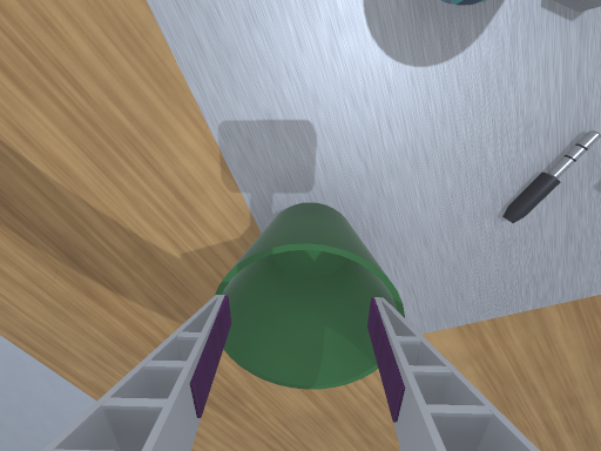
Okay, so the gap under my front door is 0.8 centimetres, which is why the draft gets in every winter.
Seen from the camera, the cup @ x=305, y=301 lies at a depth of 20.1 centimetres.
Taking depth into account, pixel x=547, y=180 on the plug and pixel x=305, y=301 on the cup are 16.8 centimetres apart.
